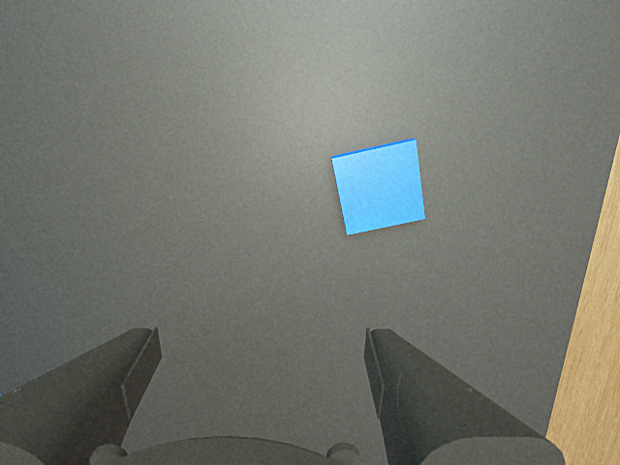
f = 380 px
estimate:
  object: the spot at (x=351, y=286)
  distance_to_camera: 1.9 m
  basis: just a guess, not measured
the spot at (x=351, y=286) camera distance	0.319 m
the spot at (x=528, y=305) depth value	0.328 m
